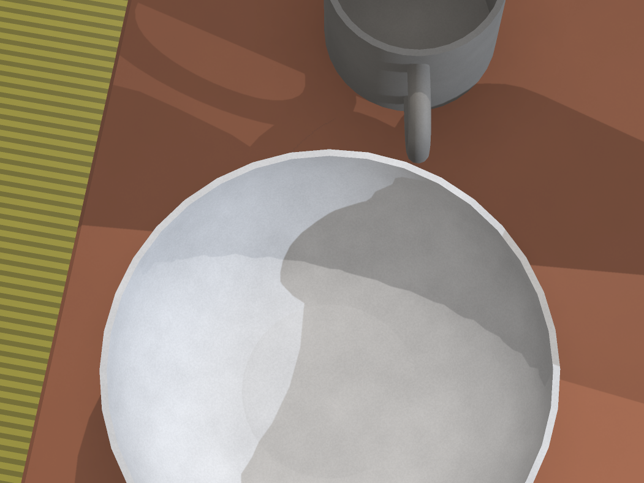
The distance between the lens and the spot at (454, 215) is 88 cm.
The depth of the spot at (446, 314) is 90 cm.
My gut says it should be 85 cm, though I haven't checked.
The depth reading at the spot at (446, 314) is 90 cm.
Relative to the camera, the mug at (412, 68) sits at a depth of 87 cm.
